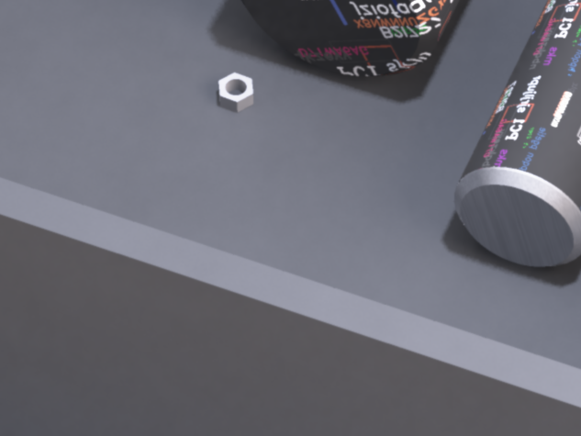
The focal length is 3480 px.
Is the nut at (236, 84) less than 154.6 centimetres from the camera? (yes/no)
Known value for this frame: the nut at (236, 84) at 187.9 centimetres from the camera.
no

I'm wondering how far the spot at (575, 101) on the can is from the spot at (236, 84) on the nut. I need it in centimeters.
20.1 centimetres

